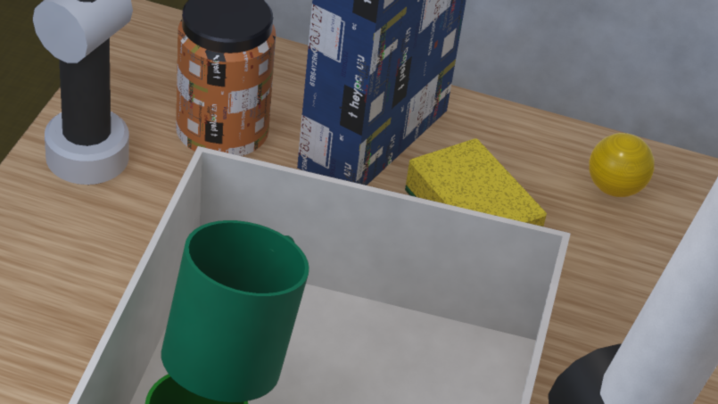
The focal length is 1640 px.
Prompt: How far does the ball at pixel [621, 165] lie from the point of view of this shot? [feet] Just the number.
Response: 4.7

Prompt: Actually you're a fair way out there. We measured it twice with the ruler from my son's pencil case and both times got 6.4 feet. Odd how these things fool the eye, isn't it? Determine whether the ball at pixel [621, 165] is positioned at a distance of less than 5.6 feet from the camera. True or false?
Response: false

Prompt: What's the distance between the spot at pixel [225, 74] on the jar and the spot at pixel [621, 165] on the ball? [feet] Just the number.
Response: 1.6

